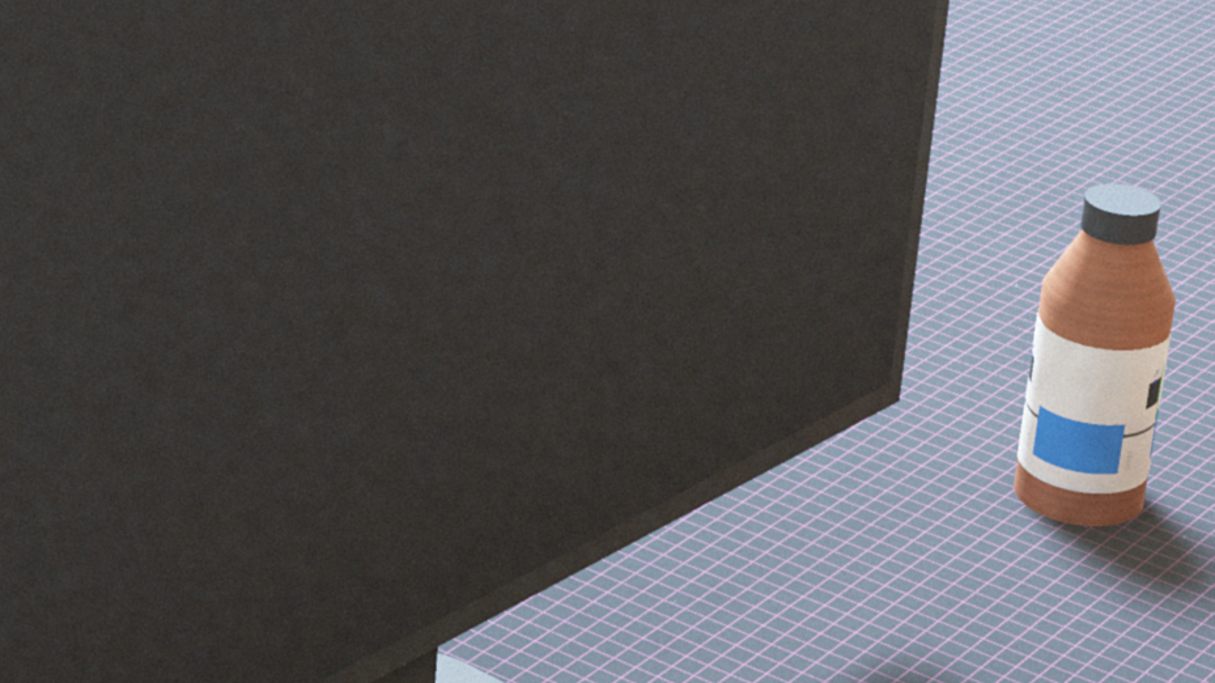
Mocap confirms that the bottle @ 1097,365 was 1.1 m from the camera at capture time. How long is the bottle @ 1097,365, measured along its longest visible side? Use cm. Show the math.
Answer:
Distance = 110.0 cm (your figure)
Edge pixels: (1074, 524), (1125, 184)
Apparent size = √((1125 − 1074)² + (524 − 184)²) = 344 px
Focal length ≈ 3660 px
Physical size = distance × apparent size / focal length = 110.0 × 344 / 3660 = 10.3 cm
